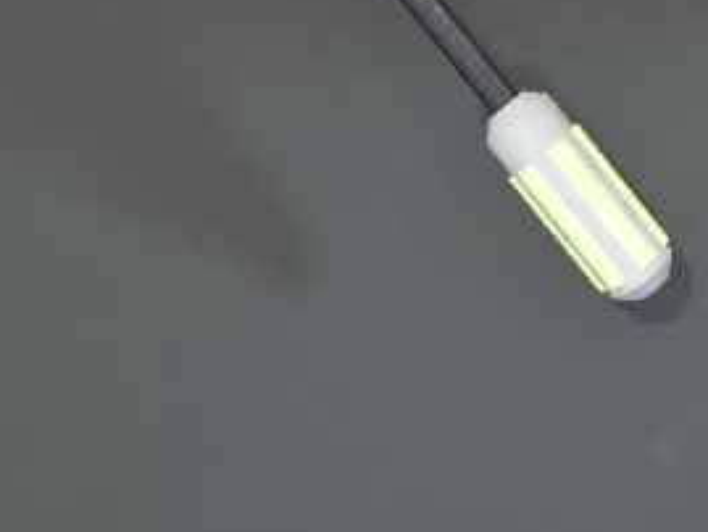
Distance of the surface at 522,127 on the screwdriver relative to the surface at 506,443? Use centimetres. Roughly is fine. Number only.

6

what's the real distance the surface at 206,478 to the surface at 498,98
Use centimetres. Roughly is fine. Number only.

9

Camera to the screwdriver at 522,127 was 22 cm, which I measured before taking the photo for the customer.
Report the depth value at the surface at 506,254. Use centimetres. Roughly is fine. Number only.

24

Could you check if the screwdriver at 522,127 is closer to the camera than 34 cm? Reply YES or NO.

YES

